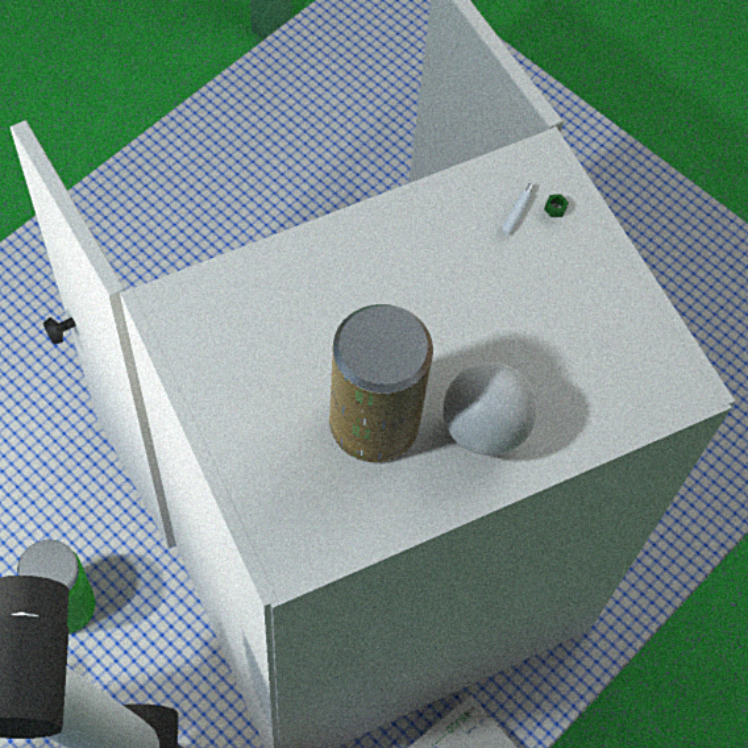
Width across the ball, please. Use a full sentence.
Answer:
Edge to edge, the ball spans 6.5 centimetres.
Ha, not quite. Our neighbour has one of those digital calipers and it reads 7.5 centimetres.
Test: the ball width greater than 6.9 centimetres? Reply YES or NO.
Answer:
YES
